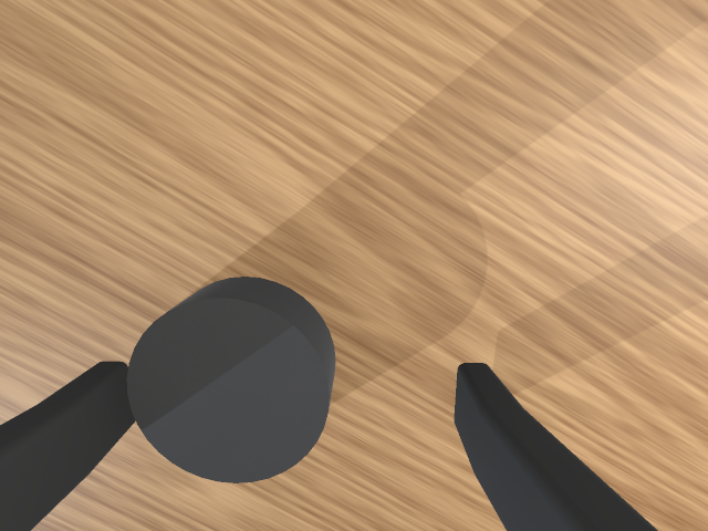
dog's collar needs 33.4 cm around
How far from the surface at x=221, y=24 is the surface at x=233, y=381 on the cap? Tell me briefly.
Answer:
They're about 9.3 cm apart.
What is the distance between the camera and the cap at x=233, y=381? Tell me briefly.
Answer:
Somewhere near 10.5 cm.
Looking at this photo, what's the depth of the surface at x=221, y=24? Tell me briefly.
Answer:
It's 10.7 cm away.
